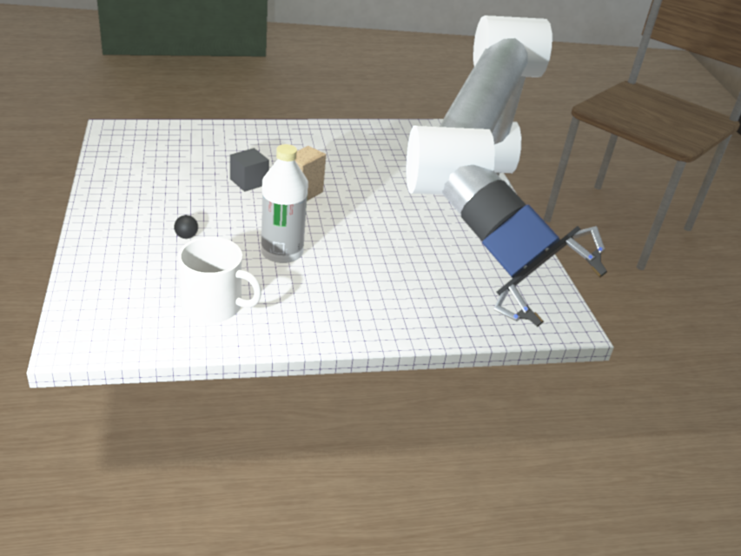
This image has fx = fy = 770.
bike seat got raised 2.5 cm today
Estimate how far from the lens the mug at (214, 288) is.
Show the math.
Actual span ≈ 10.3 cm
Edges: (180, 281), (255, 277)
Span in pixels = √((255 − 180)² + (281 − 277)²) = 75 px
Distance = focal length × actual span ÷ span in pixels = 770 × 10.3 ÷ 75 = 105.7 cm
